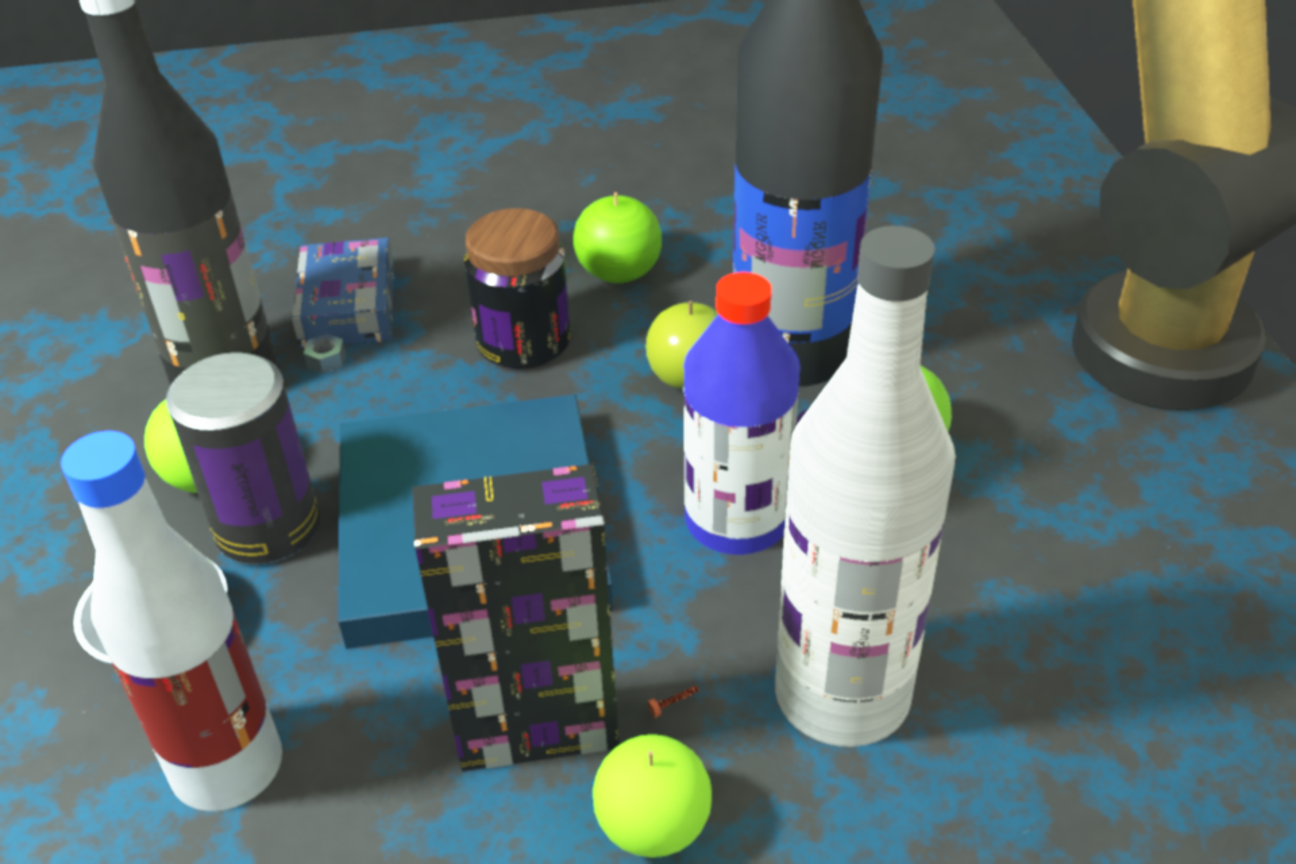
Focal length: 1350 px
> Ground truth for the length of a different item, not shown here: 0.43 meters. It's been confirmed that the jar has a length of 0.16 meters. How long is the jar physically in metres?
0.16
